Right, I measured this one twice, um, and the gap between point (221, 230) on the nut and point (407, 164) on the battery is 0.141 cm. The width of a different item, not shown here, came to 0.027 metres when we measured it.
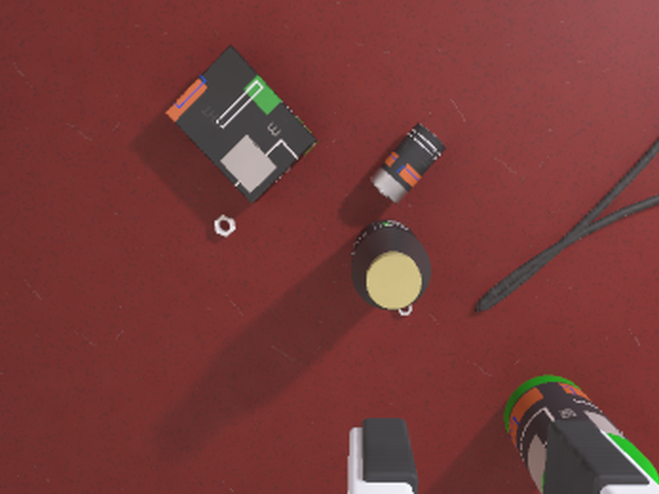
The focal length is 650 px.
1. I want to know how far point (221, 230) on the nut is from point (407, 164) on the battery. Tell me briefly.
0.141 cm can't be right. It looks like about 0.141 metres.
